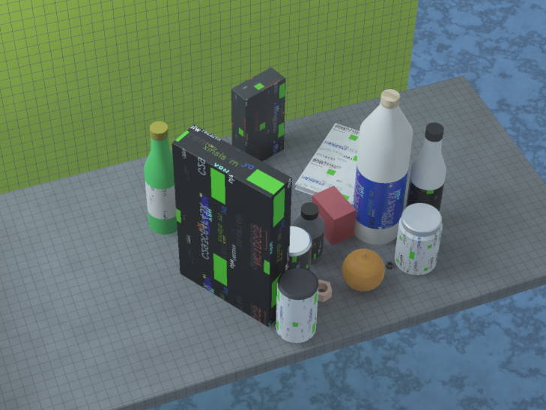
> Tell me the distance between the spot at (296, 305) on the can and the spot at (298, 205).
approximately 1.1 ft
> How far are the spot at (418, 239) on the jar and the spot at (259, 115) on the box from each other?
approximately 1.3 ft
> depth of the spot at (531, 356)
approximately 10 ft
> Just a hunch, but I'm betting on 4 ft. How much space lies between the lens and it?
approximately 10 ft
